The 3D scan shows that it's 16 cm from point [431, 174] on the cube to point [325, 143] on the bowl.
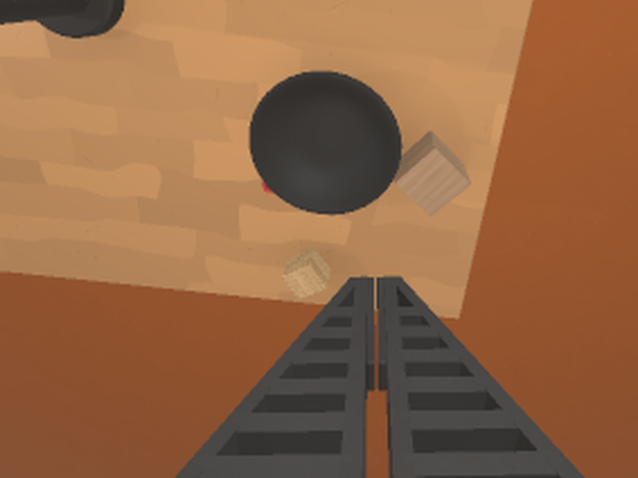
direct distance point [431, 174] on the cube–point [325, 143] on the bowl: 16 cm
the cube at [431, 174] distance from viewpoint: 50 cm
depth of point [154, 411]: 277 cm
